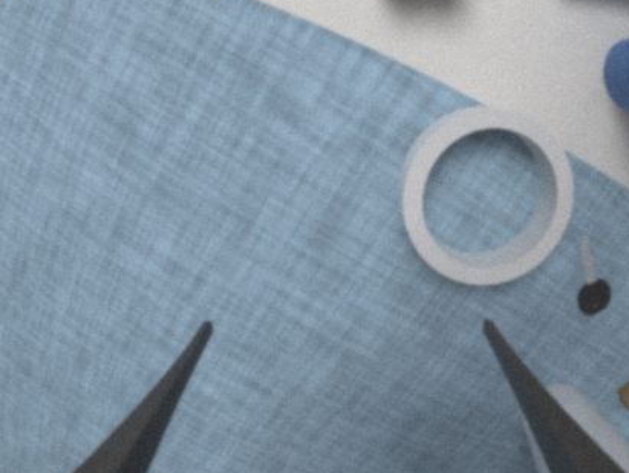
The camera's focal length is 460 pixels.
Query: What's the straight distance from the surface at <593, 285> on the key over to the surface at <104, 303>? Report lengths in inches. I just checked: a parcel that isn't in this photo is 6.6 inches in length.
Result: 12.7
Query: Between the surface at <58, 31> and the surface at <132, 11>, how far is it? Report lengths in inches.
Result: 2.1
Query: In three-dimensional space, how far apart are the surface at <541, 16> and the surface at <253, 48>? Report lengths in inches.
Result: 6.4
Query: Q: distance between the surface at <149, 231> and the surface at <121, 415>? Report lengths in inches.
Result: 6.3
